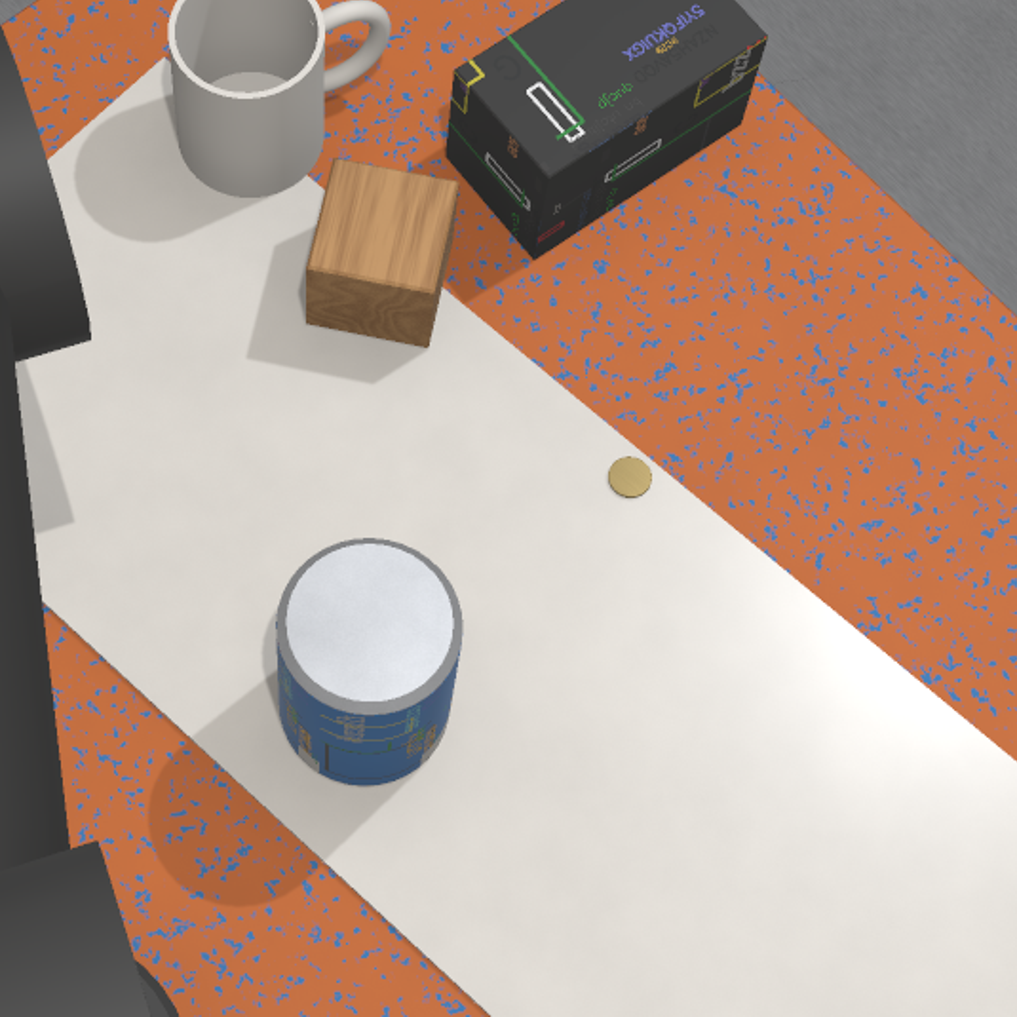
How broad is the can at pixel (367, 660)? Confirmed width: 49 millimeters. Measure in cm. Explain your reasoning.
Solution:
Actual size ~ 4.9 cm (from the question)
Answer: 4.9 cm
